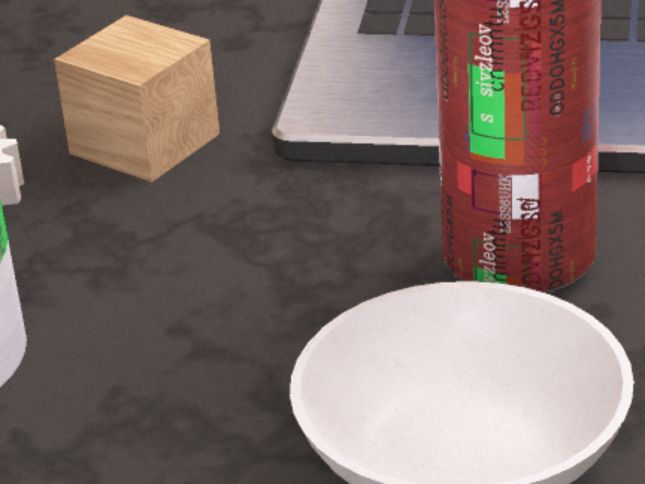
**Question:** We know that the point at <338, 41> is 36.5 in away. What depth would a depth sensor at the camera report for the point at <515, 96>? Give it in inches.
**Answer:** 27.9 in

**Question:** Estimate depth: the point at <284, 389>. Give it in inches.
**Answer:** 28.5 in

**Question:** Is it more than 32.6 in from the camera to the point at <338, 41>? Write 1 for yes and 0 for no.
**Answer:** 1

